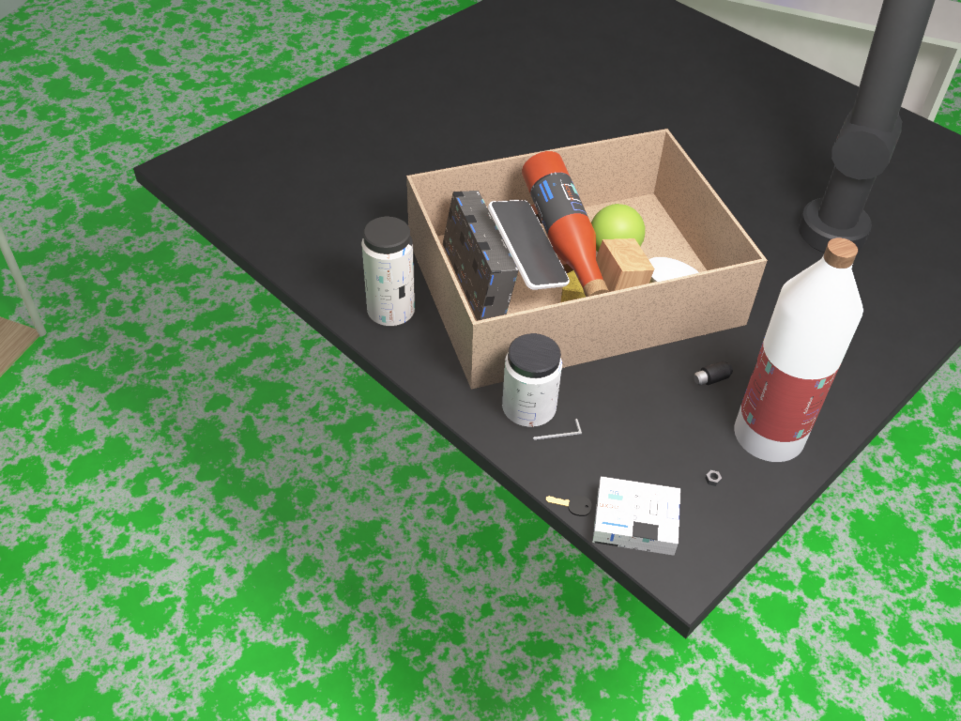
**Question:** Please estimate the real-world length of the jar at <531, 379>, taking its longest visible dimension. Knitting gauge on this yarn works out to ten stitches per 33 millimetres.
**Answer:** about 118 millimetres

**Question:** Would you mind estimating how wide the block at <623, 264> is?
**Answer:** about 63 millimetres

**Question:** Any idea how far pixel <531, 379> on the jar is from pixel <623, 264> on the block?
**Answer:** about 228 millimetres

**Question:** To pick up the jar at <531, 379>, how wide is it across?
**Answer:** about 67 millimetres

